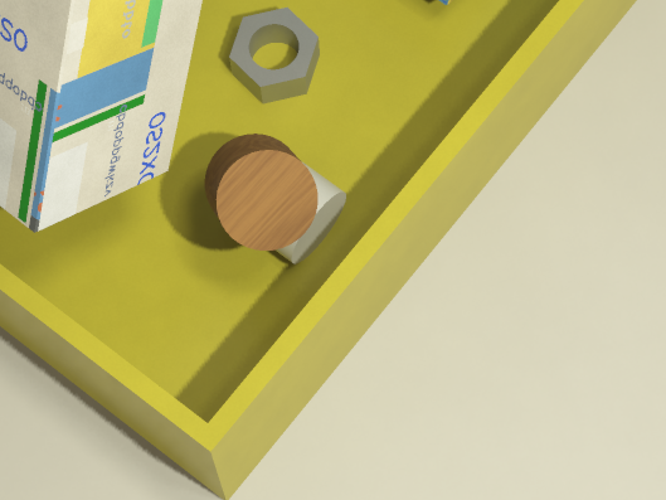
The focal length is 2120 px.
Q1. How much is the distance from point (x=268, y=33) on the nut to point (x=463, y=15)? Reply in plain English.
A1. Measured point to point, point (x=268, y=33) on the nut and point (x=463, y=15) are 0.082 m apart.

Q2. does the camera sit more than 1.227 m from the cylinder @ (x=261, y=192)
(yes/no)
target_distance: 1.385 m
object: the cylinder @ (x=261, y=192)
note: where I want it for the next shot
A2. No

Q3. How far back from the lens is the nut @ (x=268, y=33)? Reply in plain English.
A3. The nut @ (x=268, y=33) has a depth from the camera of 0.867 m.

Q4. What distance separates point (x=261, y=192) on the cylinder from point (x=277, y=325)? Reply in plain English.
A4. The straight-line distance between point (x=261, y=192) on the cylinder and point (x=277, y=325) is 0.078 m.

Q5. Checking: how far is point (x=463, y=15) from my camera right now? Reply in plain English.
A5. The z-distance from the camera to point (x=463, y=15) is 0.877 m.

